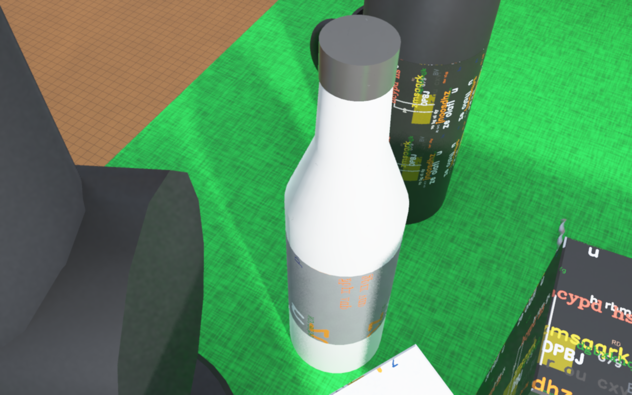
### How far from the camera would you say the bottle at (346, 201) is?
0.27 meters

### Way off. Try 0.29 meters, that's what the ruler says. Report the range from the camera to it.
0.29 meters

